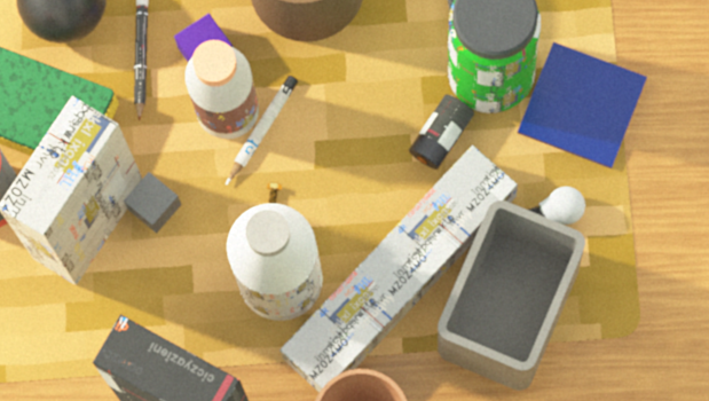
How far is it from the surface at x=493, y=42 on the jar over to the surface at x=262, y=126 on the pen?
They're about 0.22 metres apart.
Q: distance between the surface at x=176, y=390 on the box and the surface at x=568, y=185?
Estimated: 0.37 metres.
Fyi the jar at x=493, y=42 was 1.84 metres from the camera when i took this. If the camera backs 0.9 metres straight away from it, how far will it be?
That would be 2.74 metres.
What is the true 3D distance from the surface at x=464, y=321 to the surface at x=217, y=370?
It comes to 0.25 metres.
